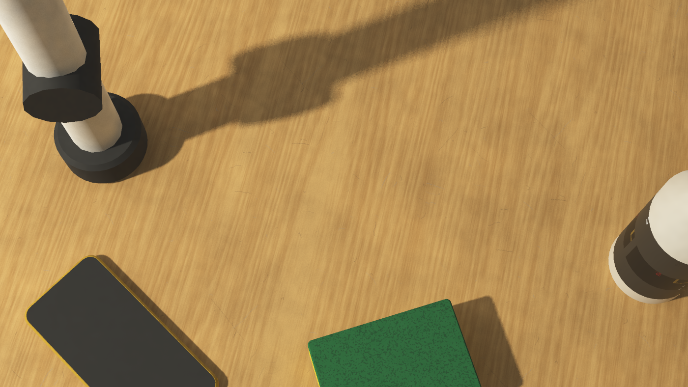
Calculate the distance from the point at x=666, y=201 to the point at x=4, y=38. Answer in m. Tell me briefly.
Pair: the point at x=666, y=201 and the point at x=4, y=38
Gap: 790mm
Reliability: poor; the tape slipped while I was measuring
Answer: Going straight from the point at x=666, y=201 to the point at x=4, y=38 covers 0.568 m.
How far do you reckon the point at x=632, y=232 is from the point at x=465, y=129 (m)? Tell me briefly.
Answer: Straight-line distance, the point at x=632, y=232 to the point at x=465, y=129: 0.172 m.
